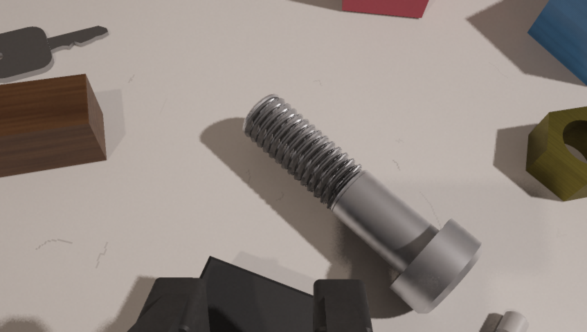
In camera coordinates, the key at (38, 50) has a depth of 209 mm.
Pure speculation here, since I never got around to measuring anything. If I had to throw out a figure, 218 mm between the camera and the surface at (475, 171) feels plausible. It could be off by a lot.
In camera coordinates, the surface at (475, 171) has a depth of 202 mm.
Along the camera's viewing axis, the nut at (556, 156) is 188 mm out.
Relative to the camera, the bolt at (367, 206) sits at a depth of 163 mm.
